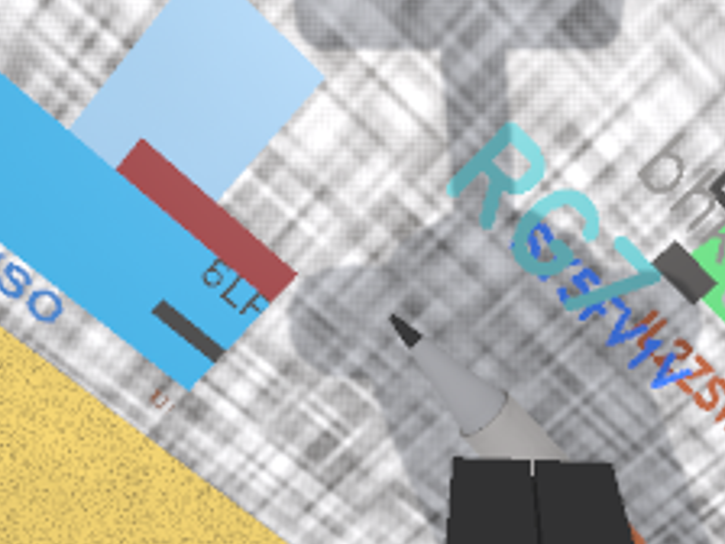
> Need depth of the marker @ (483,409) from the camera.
The camera is 259 mm from the marker @ (483,409).
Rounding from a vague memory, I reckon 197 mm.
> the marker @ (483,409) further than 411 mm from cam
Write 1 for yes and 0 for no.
0
